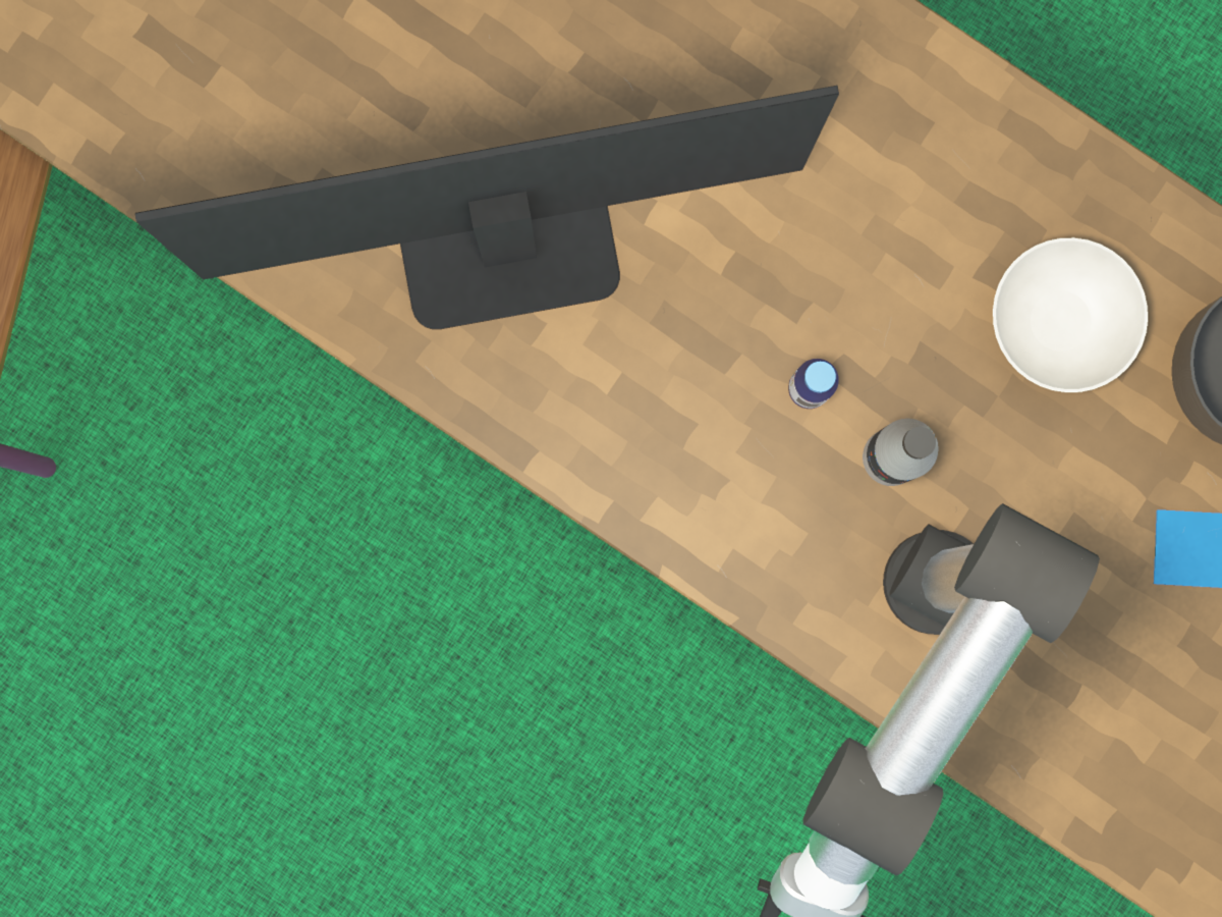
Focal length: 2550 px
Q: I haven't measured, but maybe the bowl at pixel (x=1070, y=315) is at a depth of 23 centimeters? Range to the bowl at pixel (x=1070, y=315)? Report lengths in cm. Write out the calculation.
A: Real span ≈ 15.6 cm
Opposite edges: (993, 315), (1147, 315)
Apparent span = 1147 − 993 = 154 px
Depth = focal length × real span / apparent span = 2550 × 15.6 / 154 = 258.3 cm
